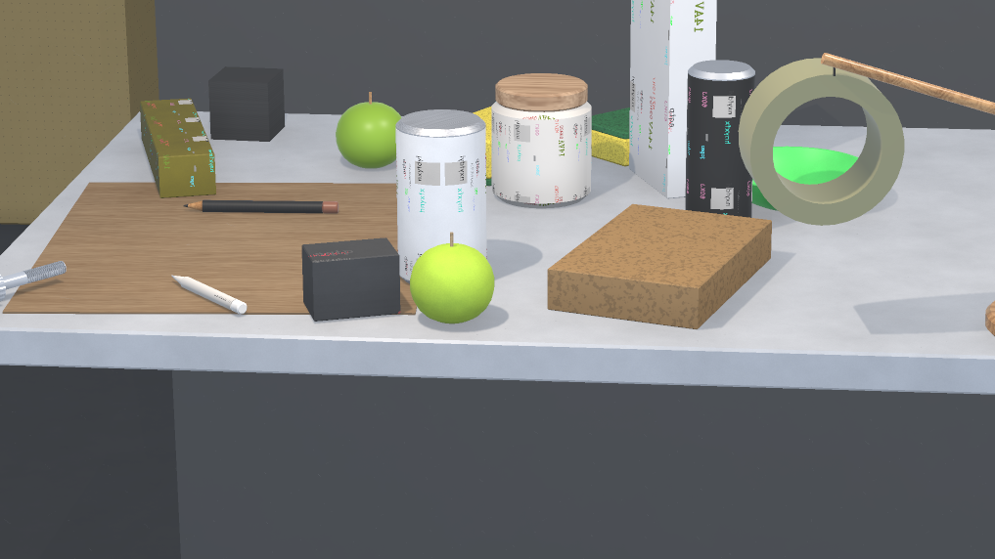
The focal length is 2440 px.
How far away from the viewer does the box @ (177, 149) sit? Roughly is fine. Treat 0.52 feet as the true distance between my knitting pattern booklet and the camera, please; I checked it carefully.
7 feet
